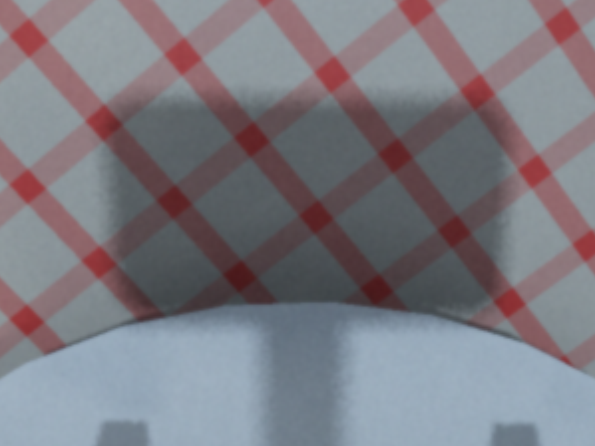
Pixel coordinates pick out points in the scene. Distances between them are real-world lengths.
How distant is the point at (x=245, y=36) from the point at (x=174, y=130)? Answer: About 0.8 inches
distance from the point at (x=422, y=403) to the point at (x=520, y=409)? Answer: About 0.7 inches
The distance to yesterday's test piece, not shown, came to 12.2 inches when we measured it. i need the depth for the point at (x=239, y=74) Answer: About 6.6 inches
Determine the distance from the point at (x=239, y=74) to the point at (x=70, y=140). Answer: About 1.3 inches
